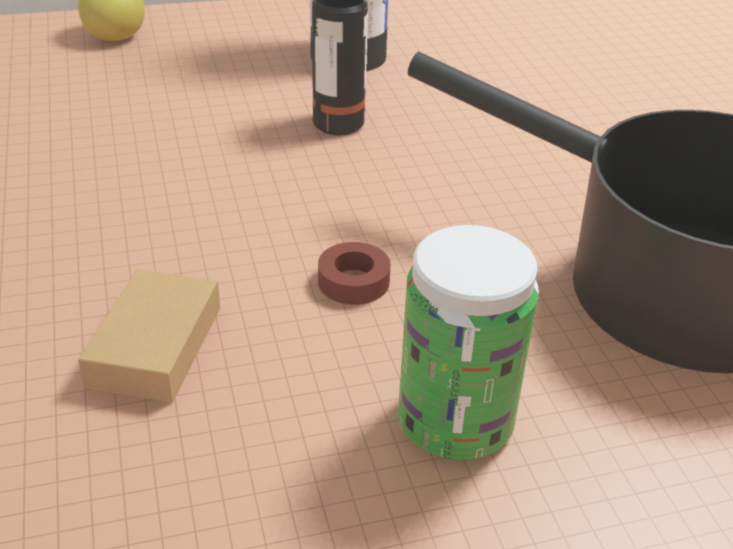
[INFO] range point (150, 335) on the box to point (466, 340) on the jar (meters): 0.242
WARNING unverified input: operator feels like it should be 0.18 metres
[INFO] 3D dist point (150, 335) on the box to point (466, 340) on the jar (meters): 0.242
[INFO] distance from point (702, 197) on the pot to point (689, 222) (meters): 0.027
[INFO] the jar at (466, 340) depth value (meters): 0.562
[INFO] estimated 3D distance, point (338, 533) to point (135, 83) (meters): 0.631
